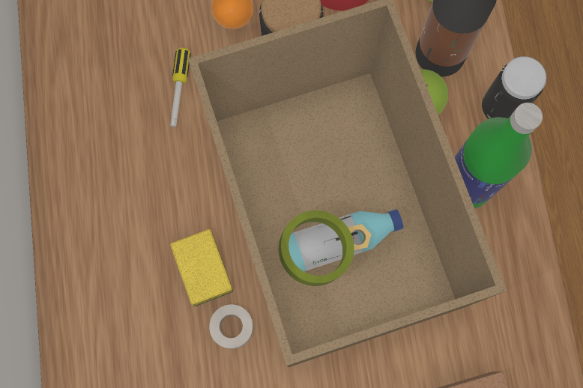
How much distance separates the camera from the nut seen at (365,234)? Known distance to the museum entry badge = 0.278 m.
1.02 m.
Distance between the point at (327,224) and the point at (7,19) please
0.558 m.
